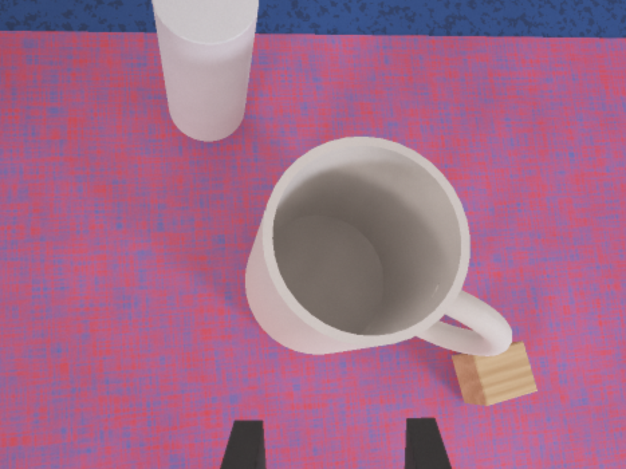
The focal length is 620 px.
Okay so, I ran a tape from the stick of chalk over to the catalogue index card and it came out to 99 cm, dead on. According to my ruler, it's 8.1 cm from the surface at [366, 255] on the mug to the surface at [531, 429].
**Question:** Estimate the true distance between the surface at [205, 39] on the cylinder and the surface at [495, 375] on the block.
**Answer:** It comes to 12.7 cm.

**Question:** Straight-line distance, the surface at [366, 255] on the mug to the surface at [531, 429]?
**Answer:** It comes to 8.1 cm.

